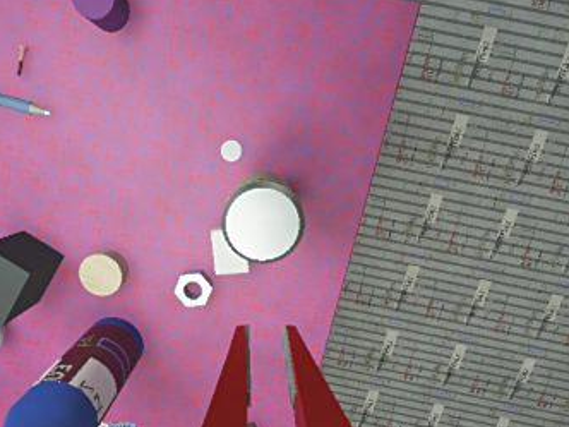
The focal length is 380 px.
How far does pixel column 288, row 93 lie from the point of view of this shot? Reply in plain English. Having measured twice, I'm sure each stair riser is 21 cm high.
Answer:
Depth: 35.1 cm.
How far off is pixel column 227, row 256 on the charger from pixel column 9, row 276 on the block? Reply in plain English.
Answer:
My estimate is 19.4 cm.
